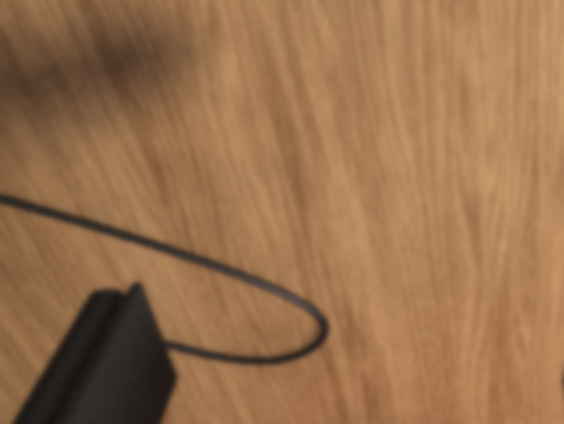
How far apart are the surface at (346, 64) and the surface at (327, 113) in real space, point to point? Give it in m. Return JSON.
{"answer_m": 0.026}
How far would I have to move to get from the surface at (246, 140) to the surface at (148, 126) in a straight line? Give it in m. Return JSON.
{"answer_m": 0.043}
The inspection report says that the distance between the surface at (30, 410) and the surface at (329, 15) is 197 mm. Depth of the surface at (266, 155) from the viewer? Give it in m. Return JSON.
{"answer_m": 0.3}
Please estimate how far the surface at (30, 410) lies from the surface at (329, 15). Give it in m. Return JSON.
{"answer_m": 0.197}
